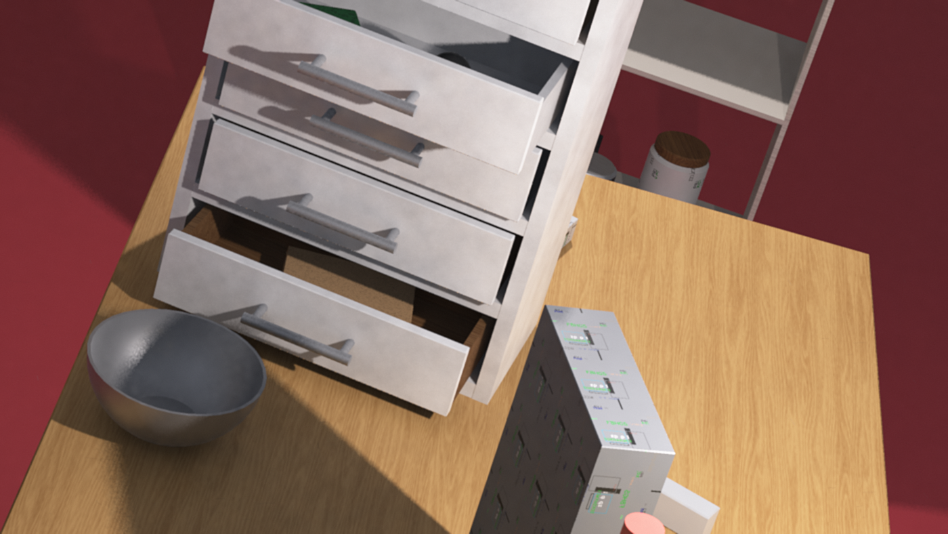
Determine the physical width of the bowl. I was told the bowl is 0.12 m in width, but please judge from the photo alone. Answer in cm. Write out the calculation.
Distance: about 230.6 cm
Endpoints: (86, 357), (258, 400)
Size in pixels = sqrt((258 - 86)^2 + (400 - 357)^2) = 177 px
Focal length: about 2580 px
Actual size = distance * size in pixels / focal length = 230.6 * 177 / 2580 = 15.8 cm
